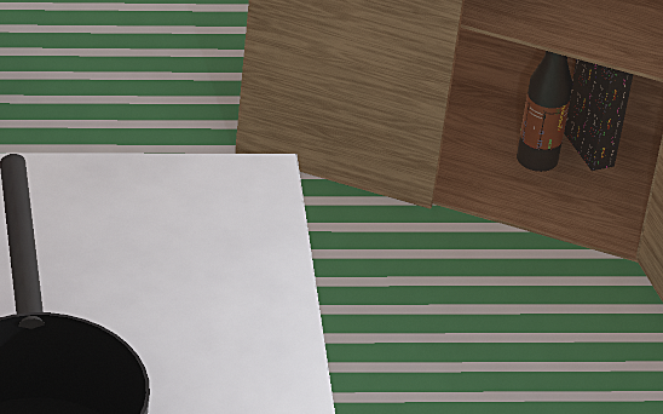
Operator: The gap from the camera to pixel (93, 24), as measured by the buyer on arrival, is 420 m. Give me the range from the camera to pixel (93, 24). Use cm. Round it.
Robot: 420 m can't be right. It looks like about 424 cm.
